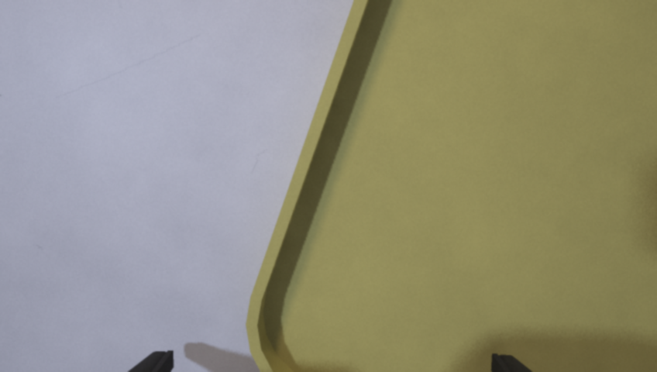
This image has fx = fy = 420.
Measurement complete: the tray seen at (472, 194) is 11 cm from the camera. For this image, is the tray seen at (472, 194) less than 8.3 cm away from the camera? No.
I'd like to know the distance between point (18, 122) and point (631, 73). About 16.1 cm.
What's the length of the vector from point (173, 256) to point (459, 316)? About 8.2 cm.
